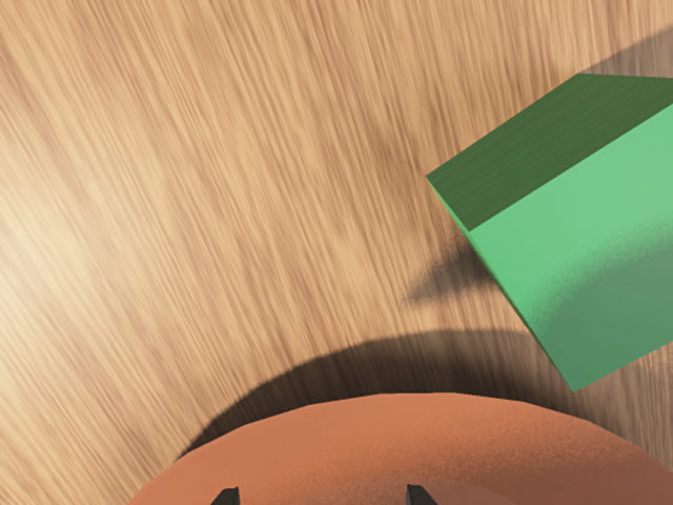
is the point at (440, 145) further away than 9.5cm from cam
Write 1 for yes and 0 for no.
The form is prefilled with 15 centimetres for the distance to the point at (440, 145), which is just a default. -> 1
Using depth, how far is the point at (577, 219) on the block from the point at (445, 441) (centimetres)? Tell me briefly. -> Roughly 10.6cm.
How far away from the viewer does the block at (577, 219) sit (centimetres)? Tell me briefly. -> Around 9.6cm.
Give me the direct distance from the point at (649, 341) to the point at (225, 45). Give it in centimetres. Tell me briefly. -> They're about 13.2cm apart.
